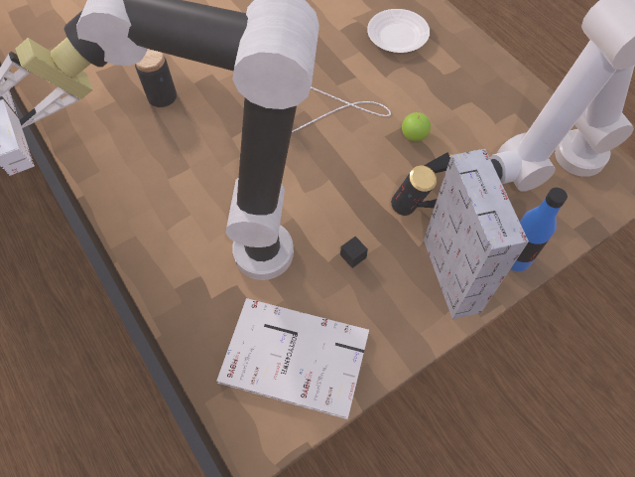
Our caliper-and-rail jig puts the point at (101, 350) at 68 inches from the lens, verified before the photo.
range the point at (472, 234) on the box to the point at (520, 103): 20.8 inches.
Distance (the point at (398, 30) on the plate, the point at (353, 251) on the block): 23.5 inches.
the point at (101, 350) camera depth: 68 inches.
